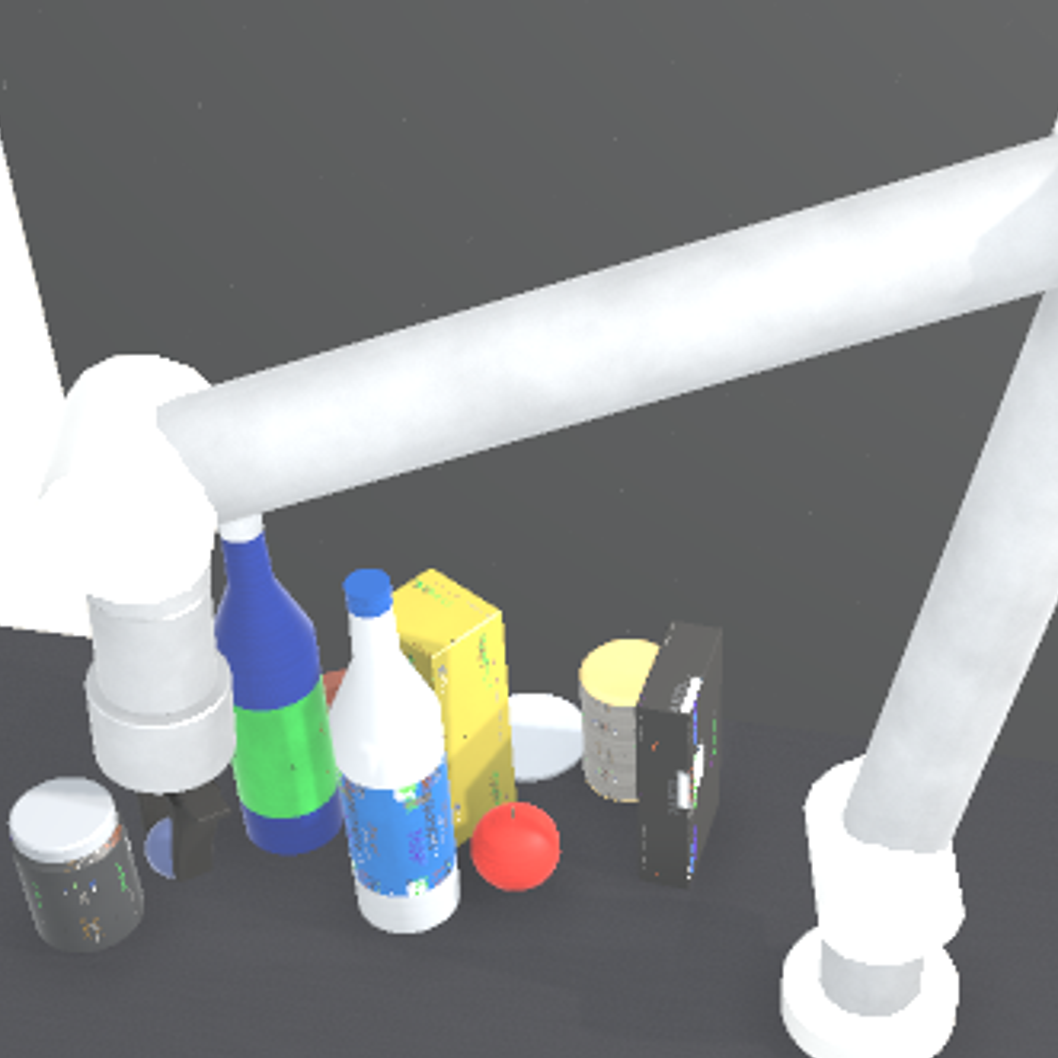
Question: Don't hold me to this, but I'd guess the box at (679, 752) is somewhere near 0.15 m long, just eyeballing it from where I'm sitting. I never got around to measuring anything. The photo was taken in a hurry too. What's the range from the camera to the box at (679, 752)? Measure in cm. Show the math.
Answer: Real span ≈ 20.0 cm
Edge pixels: (679, 621), (679, 886)
Apparent span = 886 - 621 = 265 px
Focal length ≈ 2110 px
Depth = focal length · real span / apparent span = 2110 · 20.0 / 265 = 159.2 cm
